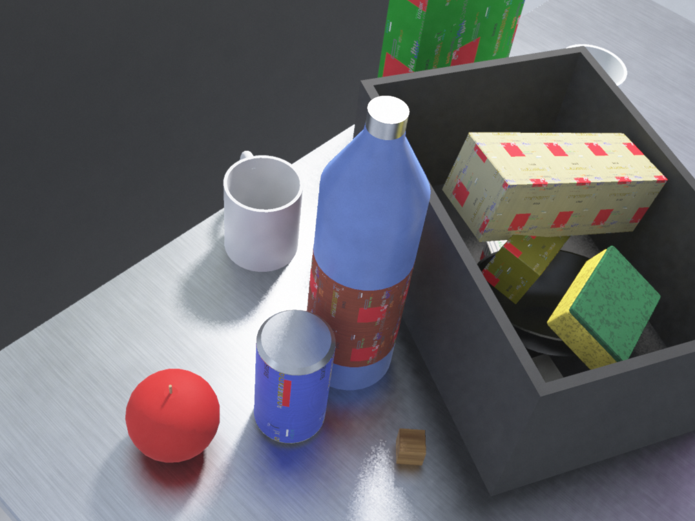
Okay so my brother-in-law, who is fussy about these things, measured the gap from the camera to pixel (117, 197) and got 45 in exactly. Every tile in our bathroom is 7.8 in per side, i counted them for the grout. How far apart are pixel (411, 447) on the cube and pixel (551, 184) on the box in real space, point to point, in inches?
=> 8.4
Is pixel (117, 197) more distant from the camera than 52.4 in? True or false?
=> False.
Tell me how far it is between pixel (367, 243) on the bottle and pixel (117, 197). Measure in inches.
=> 26.3
